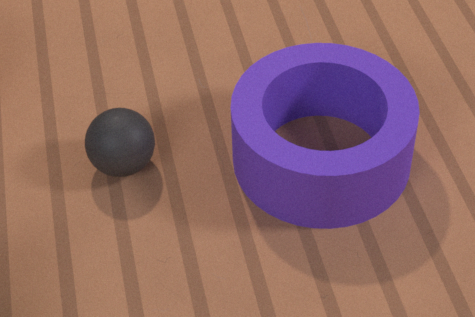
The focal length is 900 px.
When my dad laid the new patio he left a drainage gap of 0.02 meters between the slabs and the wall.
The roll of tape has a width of 0.108 meters.
